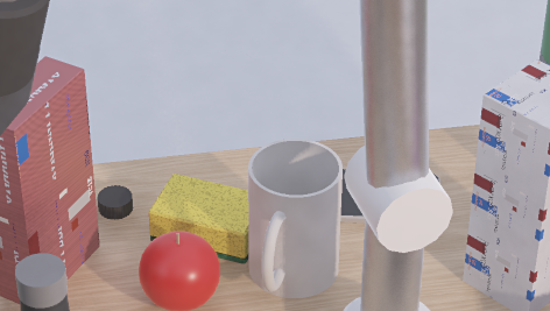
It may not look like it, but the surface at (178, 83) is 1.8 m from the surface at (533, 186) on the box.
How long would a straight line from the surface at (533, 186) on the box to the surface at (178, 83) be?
I get 1.8 m.
